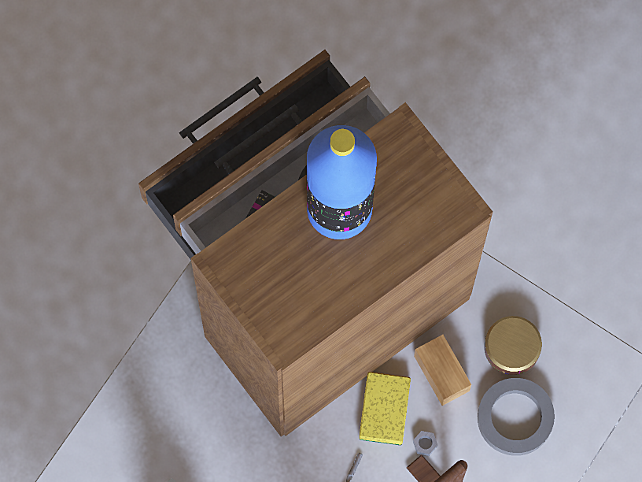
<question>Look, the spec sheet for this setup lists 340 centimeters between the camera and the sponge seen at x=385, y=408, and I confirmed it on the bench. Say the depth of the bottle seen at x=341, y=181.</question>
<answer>283 centimeters</answer>
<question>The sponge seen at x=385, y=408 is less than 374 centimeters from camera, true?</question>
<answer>Yes</answer>
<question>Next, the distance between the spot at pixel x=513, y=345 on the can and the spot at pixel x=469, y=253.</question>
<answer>29 centimeters</answer>
